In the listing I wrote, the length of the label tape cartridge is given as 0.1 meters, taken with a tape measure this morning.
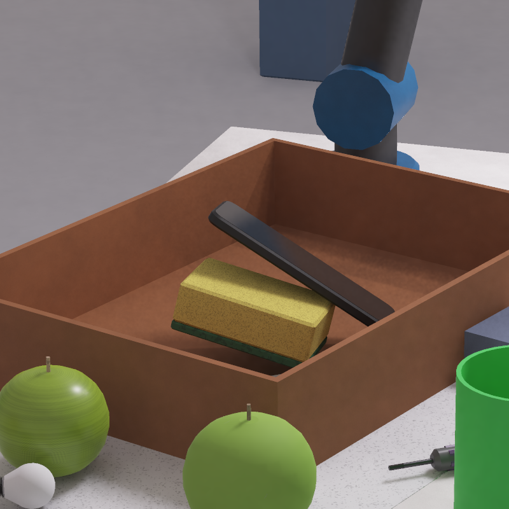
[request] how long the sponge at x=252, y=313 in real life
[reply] roughly 0.11 meters
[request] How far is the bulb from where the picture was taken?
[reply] roughly 1.61 meters
